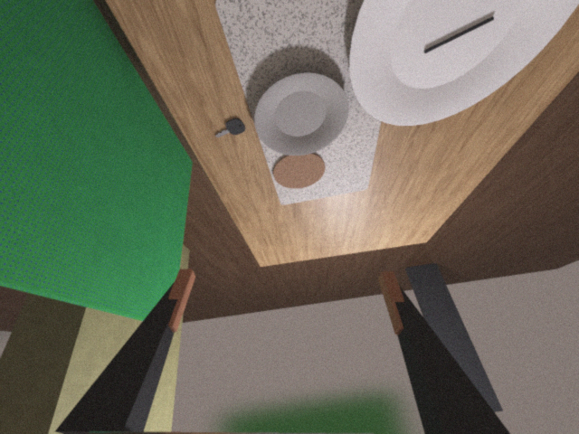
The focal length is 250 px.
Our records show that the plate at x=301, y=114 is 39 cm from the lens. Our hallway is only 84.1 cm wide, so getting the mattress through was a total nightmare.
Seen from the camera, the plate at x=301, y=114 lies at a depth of 39 cm.
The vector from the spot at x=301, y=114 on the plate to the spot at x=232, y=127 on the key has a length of 11.3 cm.
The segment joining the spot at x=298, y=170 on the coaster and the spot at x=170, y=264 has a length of 68.4 cm.
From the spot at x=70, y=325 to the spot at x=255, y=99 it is 125.6 cm.
